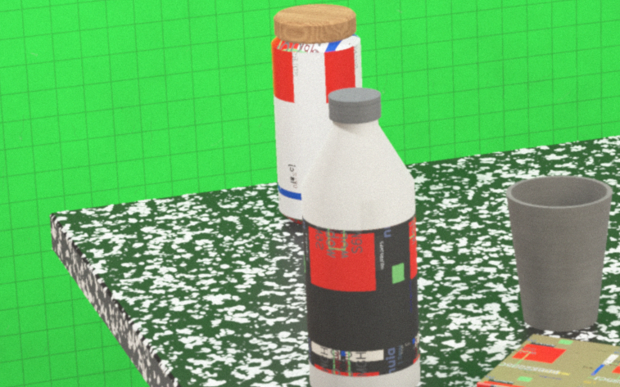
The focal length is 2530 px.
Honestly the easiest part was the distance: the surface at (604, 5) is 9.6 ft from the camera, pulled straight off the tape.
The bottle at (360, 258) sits 6 ft from the camera.
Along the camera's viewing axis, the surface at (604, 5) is 9.6 ft out.
